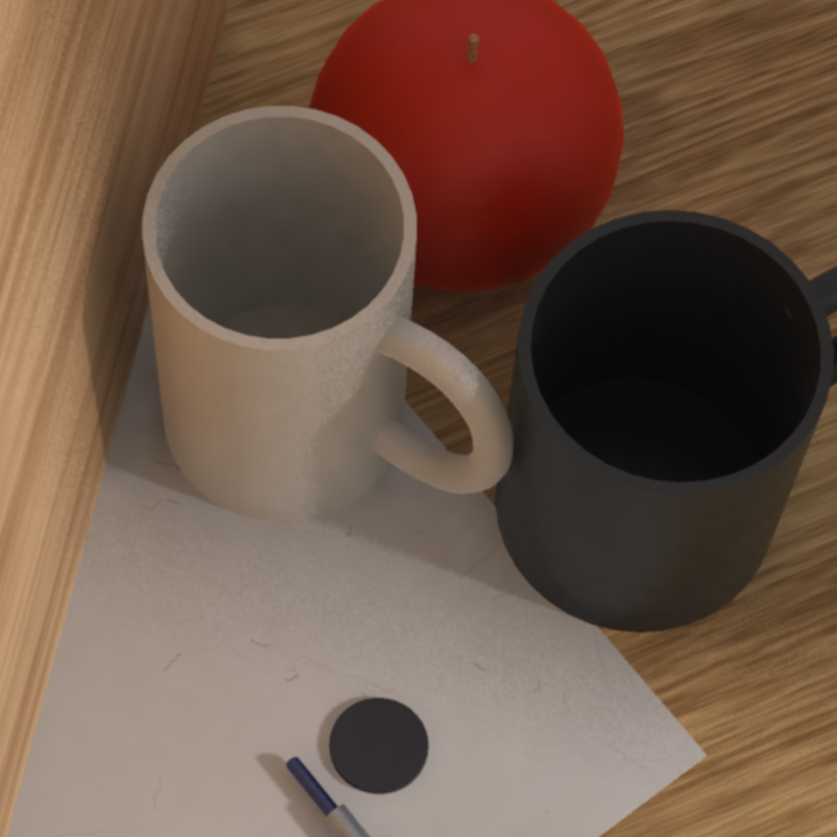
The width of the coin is 2.5 cm.
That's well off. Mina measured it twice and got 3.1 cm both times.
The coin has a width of 3.1 cm.
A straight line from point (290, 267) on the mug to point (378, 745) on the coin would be 15.9 cm long.
